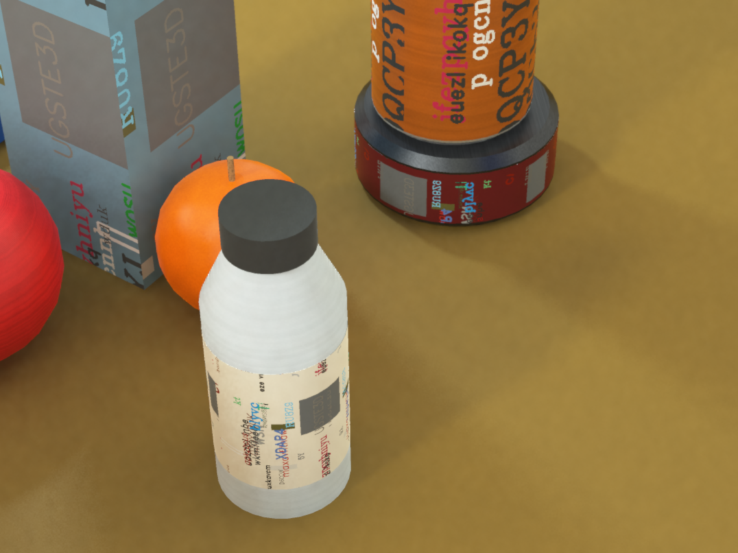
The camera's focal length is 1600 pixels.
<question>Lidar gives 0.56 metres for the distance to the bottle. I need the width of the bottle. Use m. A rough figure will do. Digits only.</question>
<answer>0.05</answer>
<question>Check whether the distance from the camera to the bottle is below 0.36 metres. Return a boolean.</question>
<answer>False</answer>
